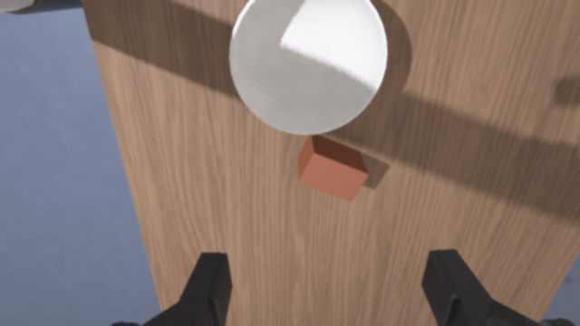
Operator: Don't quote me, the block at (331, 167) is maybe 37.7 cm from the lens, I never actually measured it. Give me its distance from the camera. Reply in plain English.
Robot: The range from the camera to the block at (331, 167) is 43.5 cm.
